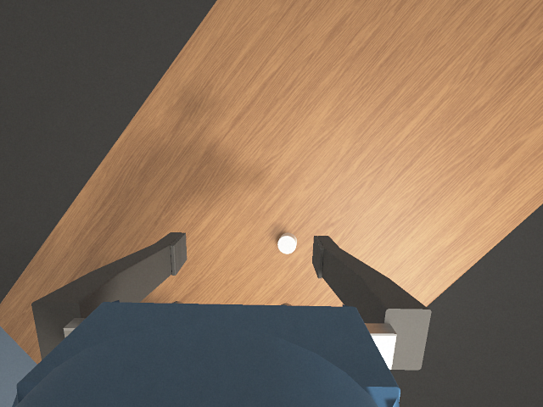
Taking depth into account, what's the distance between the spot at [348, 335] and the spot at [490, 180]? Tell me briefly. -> That's roughly 48.2 cm.
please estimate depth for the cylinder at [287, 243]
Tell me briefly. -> That's 44.9 cm.
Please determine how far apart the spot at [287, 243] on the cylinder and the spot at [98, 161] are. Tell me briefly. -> 155.2 cm
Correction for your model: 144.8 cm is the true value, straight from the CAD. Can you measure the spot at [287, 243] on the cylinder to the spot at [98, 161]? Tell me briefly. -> The stated value is 144.8 cm.
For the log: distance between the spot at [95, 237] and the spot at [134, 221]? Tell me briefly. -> 9 cm
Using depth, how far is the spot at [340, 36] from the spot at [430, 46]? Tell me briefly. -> 13 cm
